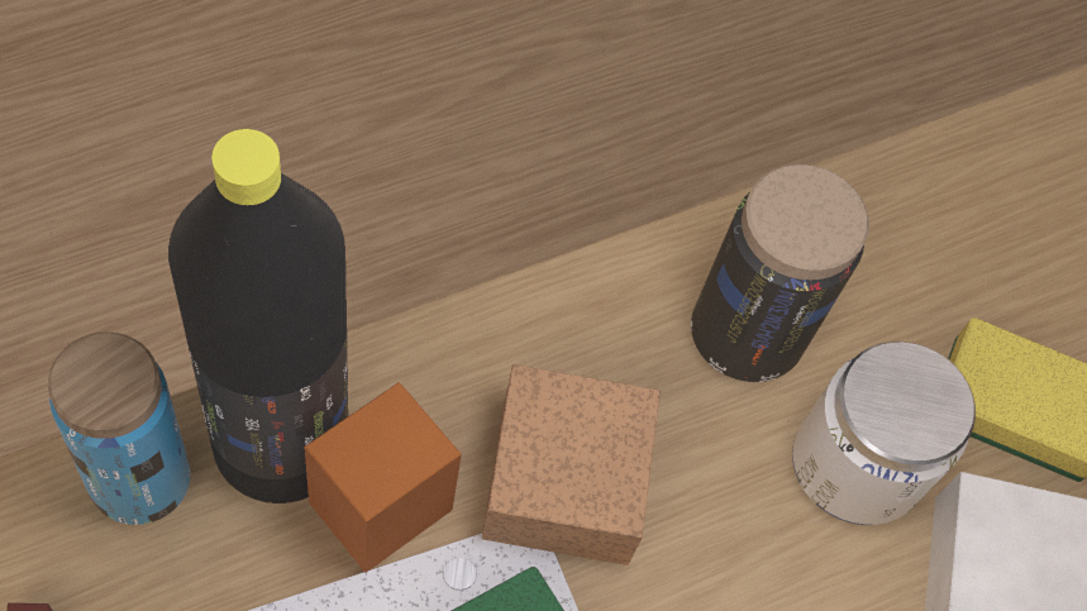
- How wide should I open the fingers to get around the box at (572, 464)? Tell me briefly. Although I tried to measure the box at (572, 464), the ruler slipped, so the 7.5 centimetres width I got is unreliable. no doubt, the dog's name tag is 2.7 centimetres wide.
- I'd say 9.3 centimetres.
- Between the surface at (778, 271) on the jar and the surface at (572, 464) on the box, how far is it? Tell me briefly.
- Roughly 16.6 centimetres.
